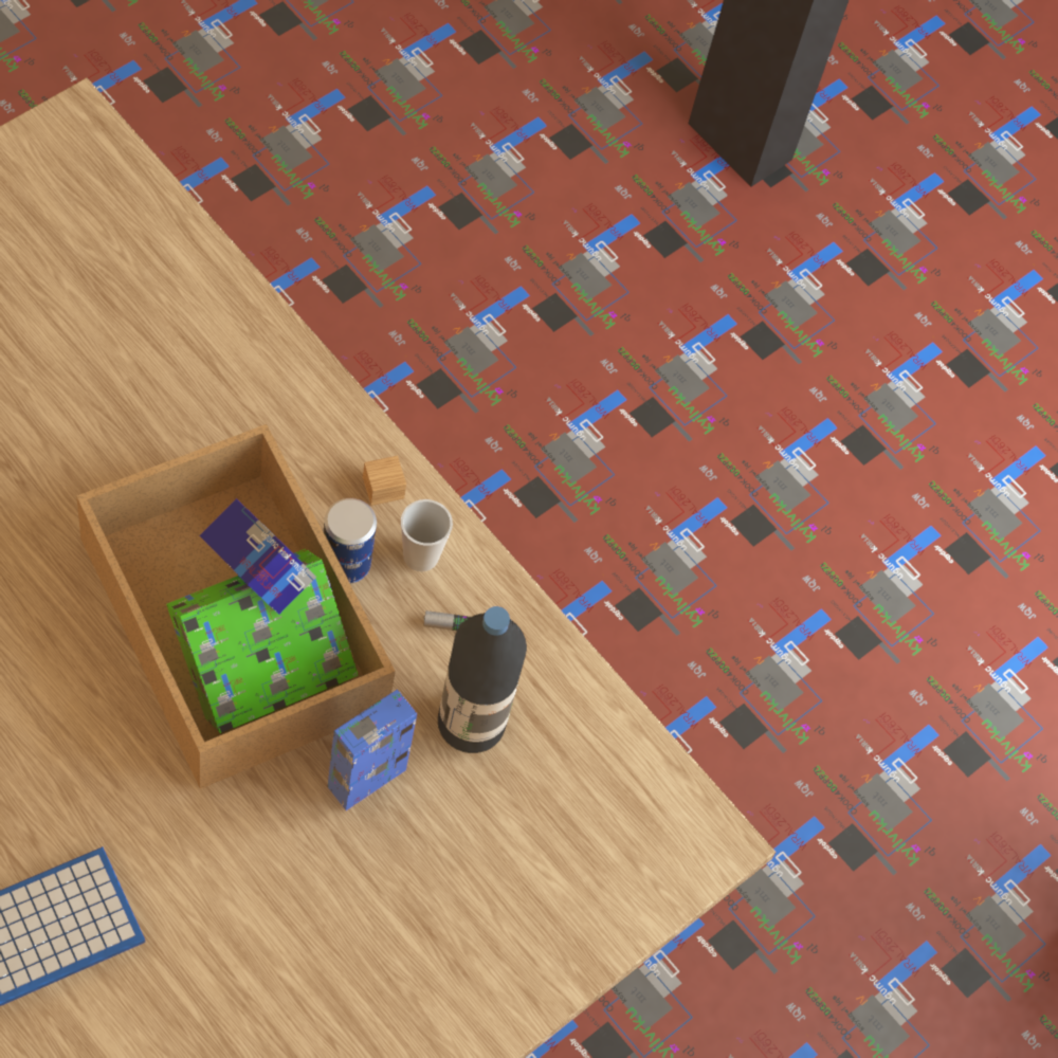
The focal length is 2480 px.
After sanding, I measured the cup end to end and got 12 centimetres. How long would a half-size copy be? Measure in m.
0.06

